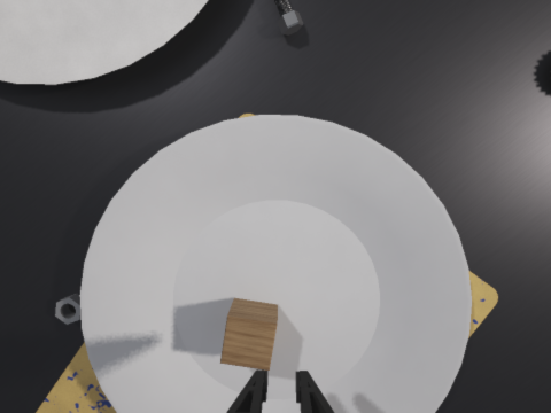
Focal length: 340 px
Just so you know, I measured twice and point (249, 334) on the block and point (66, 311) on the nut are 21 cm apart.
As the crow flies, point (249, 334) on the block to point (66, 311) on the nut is 21 cm.
